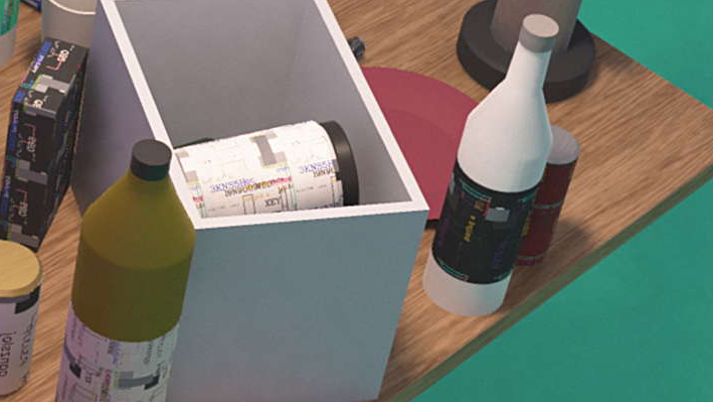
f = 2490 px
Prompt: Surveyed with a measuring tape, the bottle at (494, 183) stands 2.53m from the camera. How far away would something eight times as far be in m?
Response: 20.24m.

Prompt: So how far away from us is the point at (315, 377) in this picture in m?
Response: 2.48m.

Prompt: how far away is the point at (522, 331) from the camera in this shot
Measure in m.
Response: 4.12m.

